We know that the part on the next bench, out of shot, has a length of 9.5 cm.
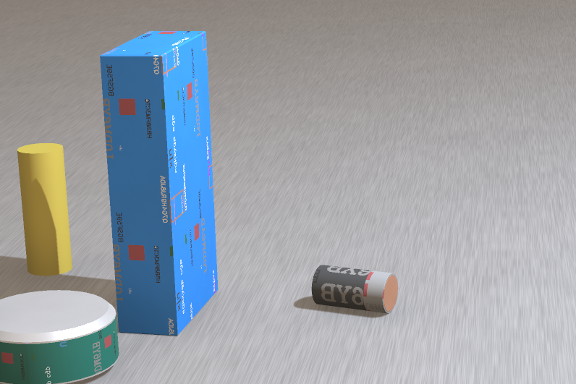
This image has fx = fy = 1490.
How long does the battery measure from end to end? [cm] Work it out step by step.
Depth ≈ 95.8 cm
Endpoints: (312, 284), (397, 294)
Span in pixels = sqrt((397 - 312)^2 + (294 - 284)^2) = 86 px
Real span = depth * span in pixels / focal length = 95.8 * 86 / 1490 = 5.5 cm
